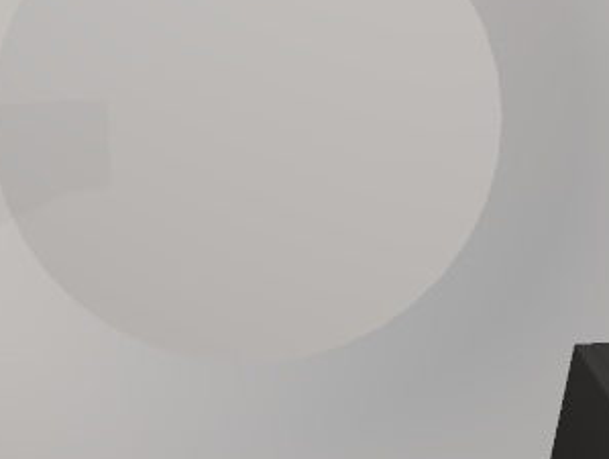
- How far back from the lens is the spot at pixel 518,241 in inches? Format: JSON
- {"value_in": 9.2}
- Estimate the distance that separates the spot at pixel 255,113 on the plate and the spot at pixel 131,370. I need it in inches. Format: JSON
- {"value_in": 2.9}
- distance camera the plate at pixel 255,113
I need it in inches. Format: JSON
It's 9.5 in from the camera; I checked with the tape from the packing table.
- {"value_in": 9.5}
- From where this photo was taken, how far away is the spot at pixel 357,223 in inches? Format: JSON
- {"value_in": 10}
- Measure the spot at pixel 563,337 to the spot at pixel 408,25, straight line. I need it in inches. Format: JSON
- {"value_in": 3.4}
